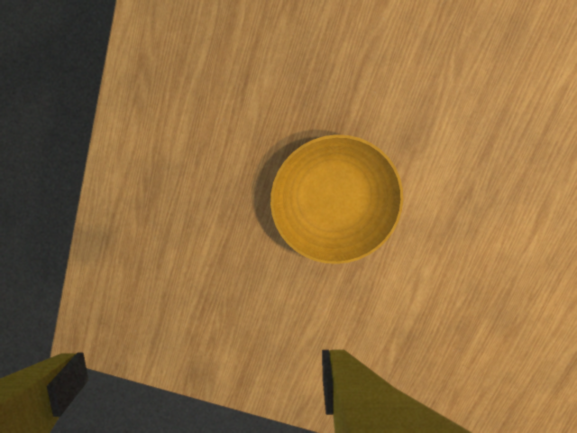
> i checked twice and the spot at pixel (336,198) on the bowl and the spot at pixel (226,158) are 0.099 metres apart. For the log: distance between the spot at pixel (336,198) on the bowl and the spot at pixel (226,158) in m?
0.099
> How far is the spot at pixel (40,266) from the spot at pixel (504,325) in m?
0.966
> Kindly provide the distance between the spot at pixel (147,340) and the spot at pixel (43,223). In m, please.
0.679
